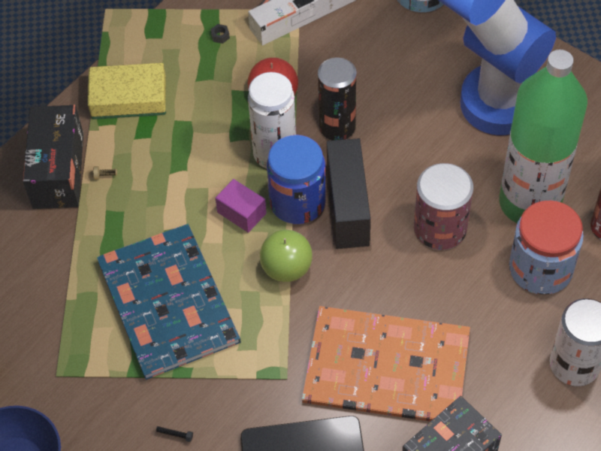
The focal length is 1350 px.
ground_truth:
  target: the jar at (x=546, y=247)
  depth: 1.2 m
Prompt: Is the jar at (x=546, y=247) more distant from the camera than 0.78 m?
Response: Yes

